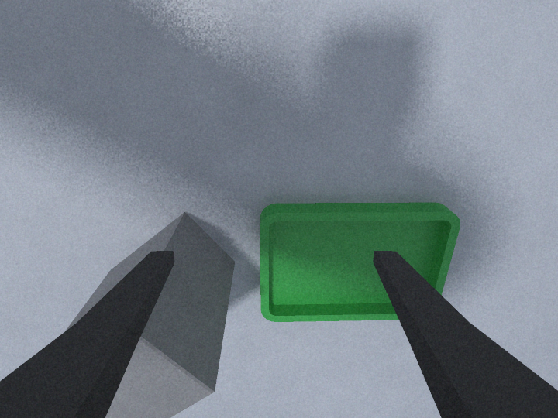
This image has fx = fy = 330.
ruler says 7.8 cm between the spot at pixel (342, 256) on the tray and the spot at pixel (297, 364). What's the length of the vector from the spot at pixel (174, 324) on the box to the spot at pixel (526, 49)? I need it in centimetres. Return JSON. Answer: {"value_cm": 16}
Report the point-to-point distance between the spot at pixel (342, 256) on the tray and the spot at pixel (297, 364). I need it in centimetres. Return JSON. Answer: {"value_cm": 7.8}
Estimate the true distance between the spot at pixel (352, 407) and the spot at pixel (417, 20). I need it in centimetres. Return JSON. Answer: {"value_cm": 21.5}
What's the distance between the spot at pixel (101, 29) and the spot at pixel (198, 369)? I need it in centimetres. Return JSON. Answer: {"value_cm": 12}
